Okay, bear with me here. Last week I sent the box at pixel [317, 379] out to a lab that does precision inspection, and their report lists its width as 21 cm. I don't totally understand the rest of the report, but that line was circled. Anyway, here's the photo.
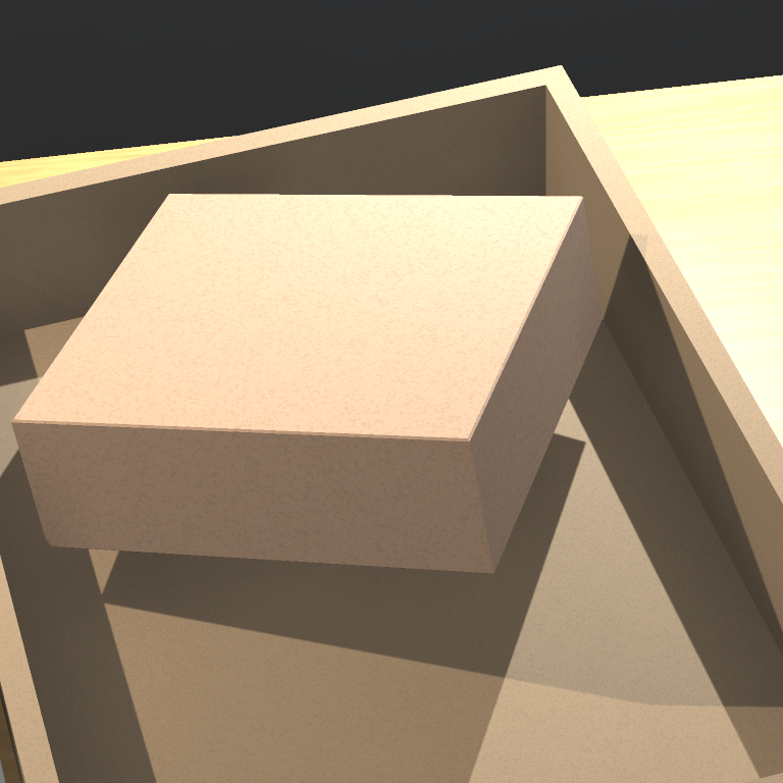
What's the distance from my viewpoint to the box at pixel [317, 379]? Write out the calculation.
Actual span = 21.0 cm (given)
Edge pixels: (39, 381), (573, 385)
Span in pixels = √((573 − 39)² + (385 − 381)²) = 534 px
Focal length ≈ 2690 px
Depth = focal length × actual span ÷ span in pixels = 2690 × 21.0 ÷ 534 = 105.8 cm
